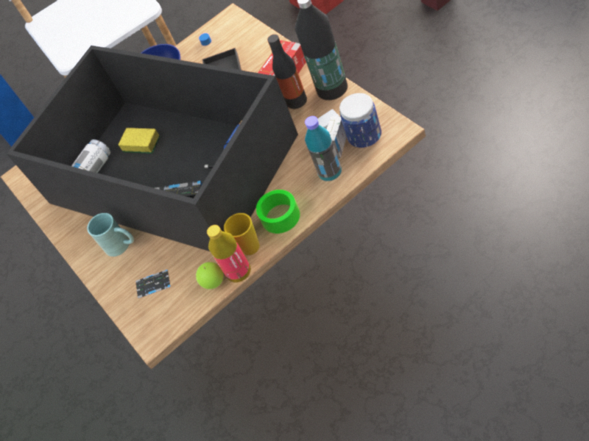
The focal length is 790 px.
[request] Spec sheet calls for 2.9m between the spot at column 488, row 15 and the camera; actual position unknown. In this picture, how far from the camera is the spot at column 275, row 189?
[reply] The depth of the spot at column 275, row 189 is 1.93m.
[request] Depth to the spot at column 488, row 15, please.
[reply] The spot at column 488, row 15 has a depth from the camera of 3.05m.
